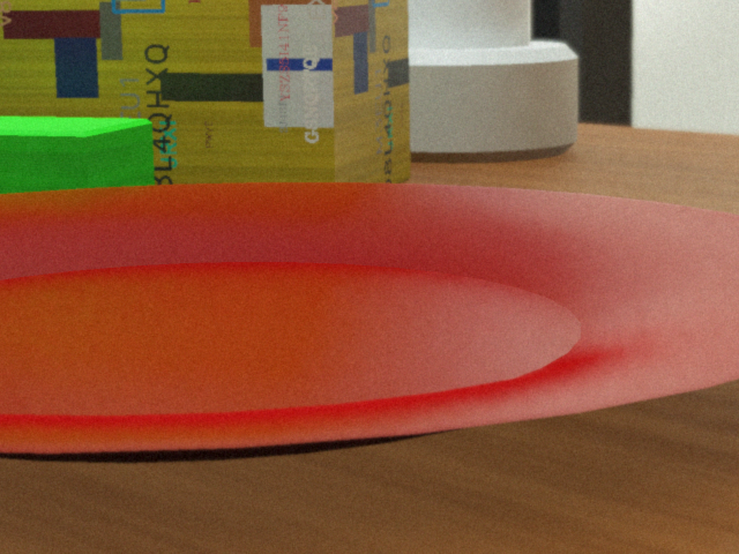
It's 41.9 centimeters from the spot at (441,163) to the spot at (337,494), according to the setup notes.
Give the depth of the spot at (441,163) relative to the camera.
67.1 centimeters

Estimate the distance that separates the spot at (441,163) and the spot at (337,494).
41.9 centimeters

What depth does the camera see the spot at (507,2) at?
67.7 centimeters

